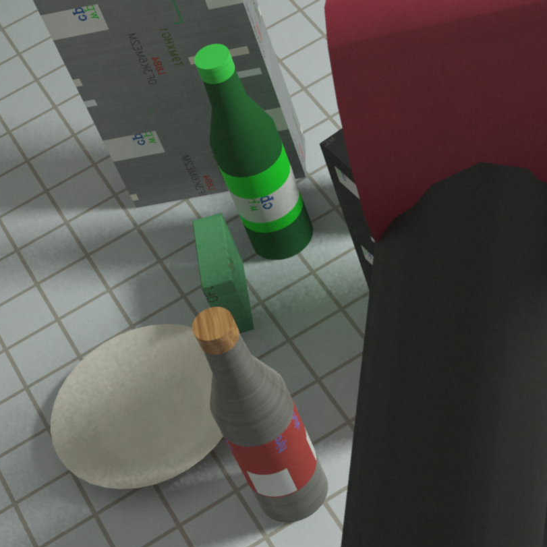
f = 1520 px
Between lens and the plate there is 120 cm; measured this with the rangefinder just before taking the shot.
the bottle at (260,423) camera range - 101.4 cm
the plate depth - 120 cm
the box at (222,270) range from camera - 118.8 cm
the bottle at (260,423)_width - 5.3 cm
